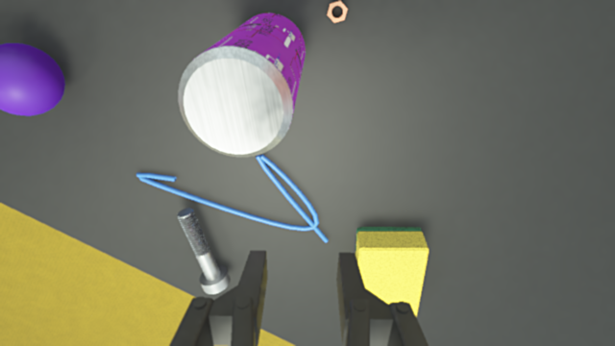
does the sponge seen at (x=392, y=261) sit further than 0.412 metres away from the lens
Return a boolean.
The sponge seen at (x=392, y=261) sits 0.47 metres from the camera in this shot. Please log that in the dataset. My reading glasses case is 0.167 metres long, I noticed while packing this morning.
True
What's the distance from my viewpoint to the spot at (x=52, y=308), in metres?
The depth is 2.617 metres.
